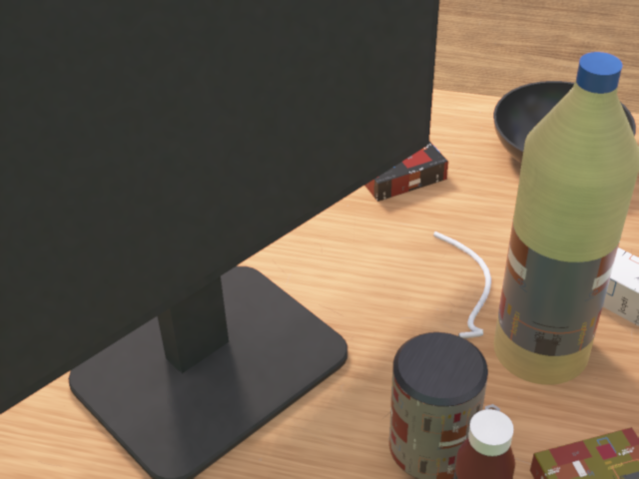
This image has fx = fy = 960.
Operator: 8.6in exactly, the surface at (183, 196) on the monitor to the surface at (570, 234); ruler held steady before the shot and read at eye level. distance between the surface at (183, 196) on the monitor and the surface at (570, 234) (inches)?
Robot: 8.6in
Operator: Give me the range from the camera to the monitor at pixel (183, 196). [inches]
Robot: 21.1in
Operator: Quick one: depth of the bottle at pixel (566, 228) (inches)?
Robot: 21.1in
